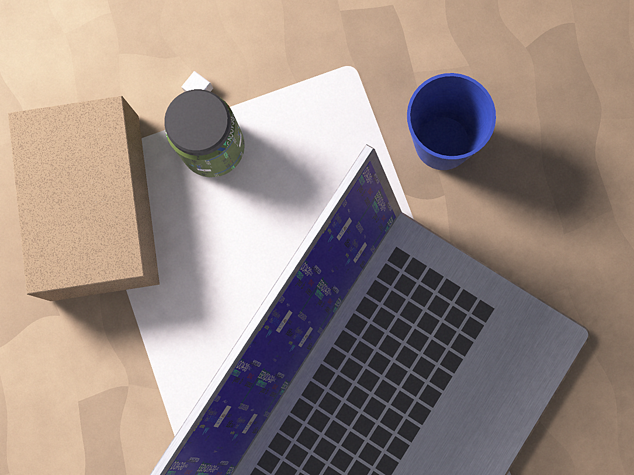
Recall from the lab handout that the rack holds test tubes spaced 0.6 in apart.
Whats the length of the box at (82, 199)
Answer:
Approximately 7.1 in
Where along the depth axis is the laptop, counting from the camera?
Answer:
Approximately 40.4 in
